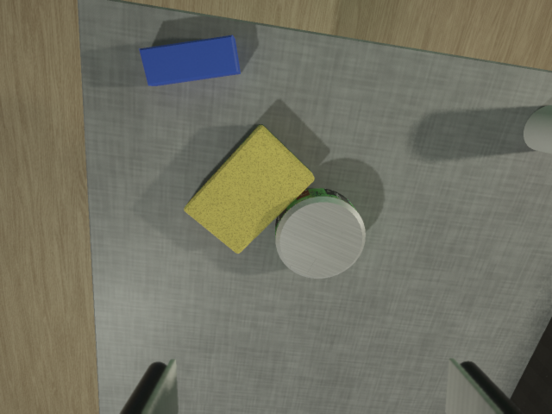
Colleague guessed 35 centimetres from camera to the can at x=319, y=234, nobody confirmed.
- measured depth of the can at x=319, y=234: 30 centimetres
